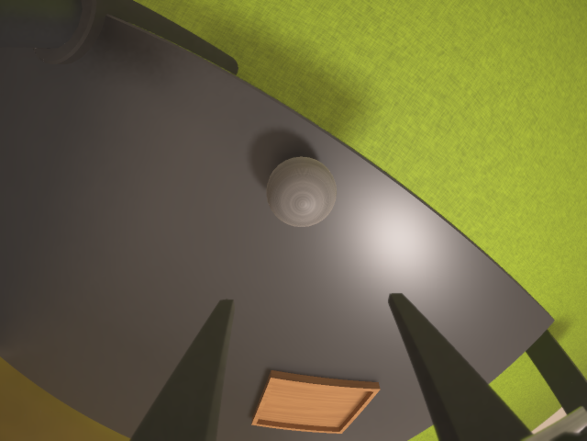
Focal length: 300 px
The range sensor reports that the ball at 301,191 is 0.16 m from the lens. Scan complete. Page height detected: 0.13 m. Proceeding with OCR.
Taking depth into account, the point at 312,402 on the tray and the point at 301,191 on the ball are 0.275 m apart.
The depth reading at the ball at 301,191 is 0.16 m.
